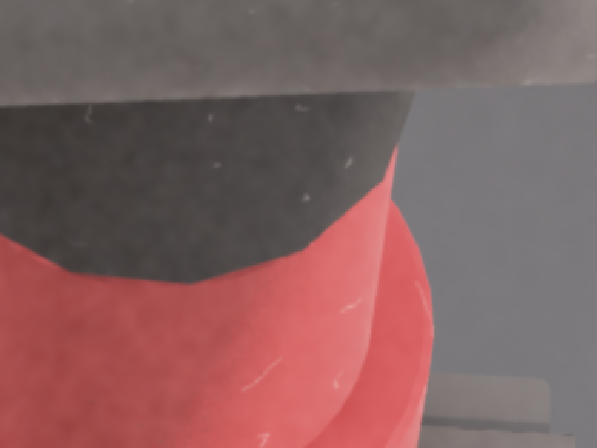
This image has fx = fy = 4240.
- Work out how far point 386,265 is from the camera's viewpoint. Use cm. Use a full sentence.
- The distance from the camera to point 386,265 is 60.6 cm.
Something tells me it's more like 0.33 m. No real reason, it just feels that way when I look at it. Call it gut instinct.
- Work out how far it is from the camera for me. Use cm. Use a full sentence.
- The camera depth at point 386,265 is 60.6 cm.
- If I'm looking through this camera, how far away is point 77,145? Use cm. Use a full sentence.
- Point 77,145 has a depth from the camera of 50.4 cm.
